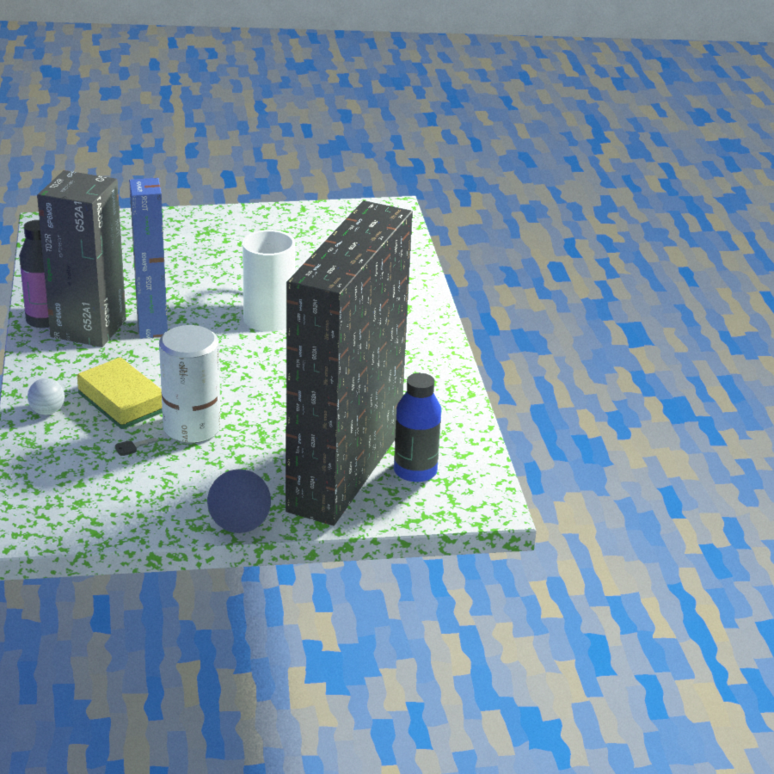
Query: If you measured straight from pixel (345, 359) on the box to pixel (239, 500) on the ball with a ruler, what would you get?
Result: 0.18 metres.
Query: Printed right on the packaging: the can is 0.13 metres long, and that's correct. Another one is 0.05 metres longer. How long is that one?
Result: 0.18 metres.
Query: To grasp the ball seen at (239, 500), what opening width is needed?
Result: 0.06 metres.
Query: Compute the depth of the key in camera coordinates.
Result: 1.73 metres.
